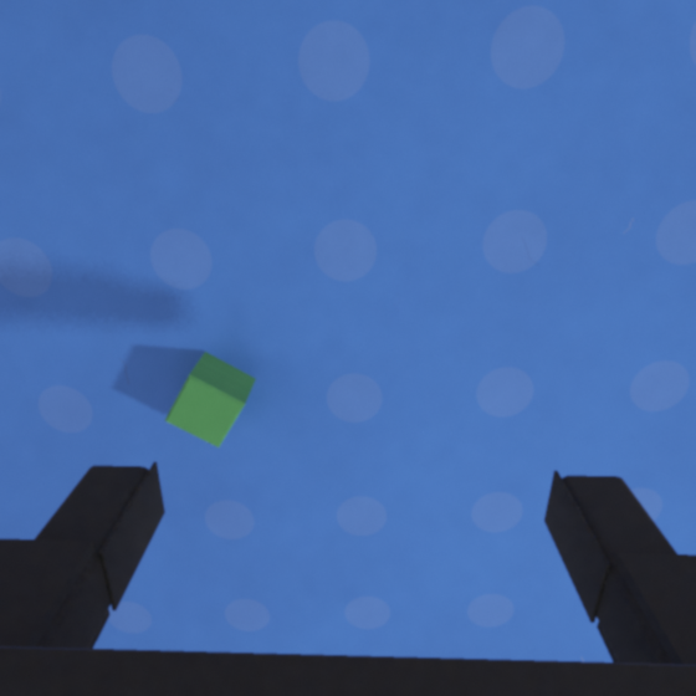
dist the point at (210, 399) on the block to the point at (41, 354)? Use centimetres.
7.5 cm
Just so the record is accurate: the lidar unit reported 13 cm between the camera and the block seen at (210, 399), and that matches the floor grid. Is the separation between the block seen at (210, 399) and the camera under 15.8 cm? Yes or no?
yes
